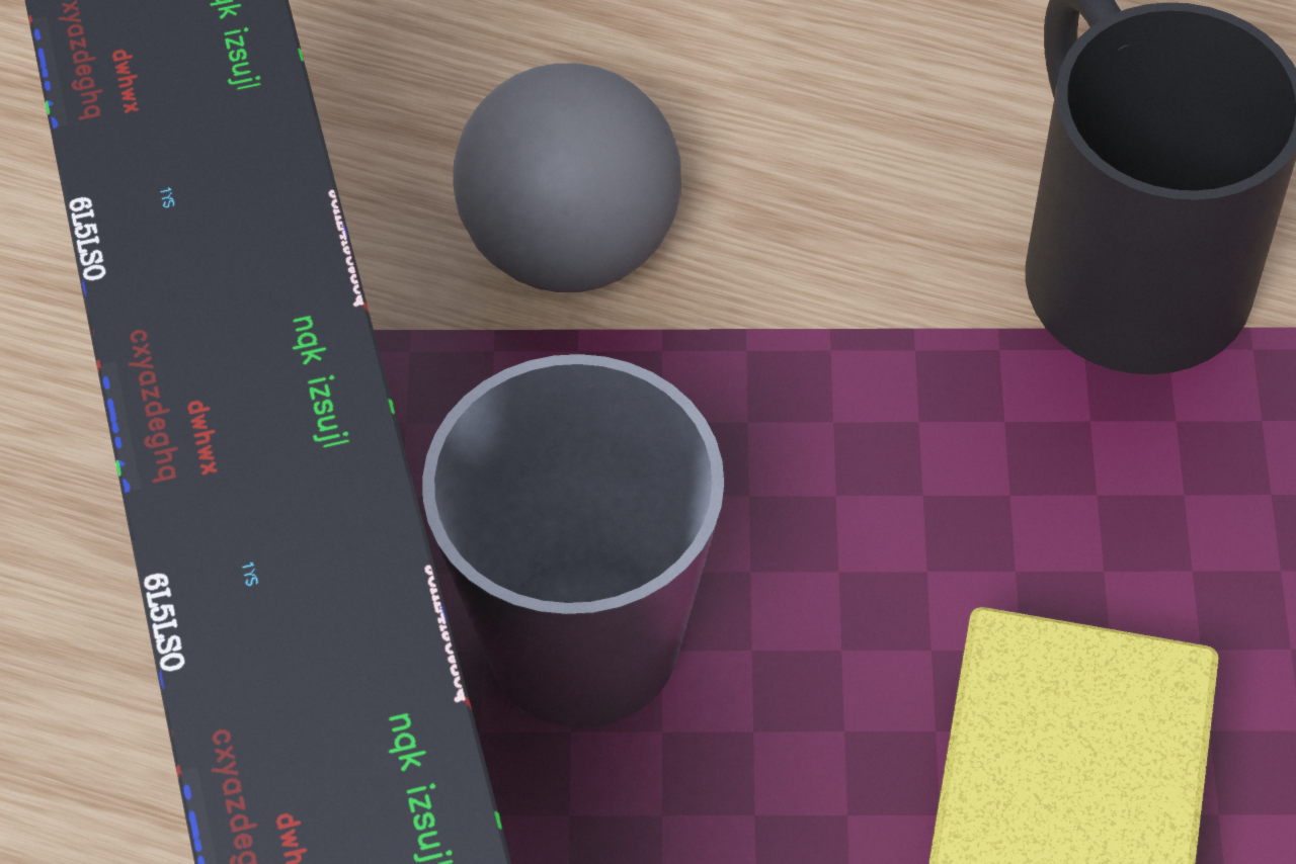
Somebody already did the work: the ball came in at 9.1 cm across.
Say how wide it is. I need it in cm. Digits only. 9.1
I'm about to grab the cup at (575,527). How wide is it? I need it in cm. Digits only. 10.1
